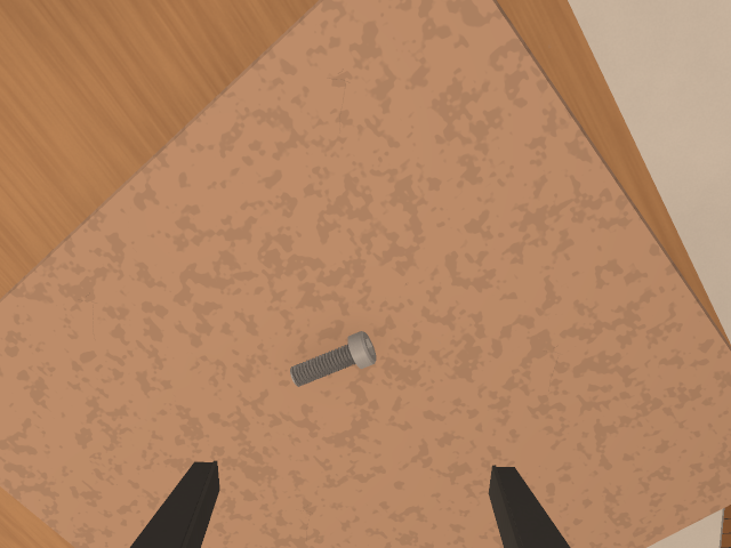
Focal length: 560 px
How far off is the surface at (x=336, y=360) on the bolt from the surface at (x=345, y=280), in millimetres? 21
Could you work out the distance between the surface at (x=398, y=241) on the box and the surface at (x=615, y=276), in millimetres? 56
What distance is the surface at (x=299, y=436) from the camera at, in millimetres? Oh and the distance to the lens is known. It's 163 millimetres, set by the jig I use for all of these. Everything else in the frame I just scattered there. 163
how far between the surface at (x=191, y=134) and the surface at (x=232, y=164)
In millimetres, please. 12
